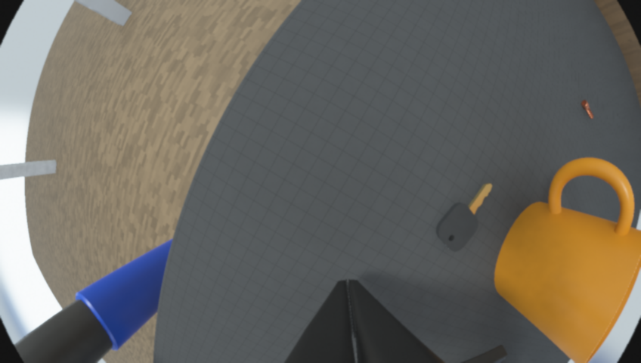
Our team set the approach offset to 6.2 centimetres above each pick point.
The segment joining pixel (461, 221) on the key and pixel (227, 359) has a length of 20.5 centimetres.
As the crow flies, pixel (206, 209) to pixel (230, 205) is 1.7 centimetres.
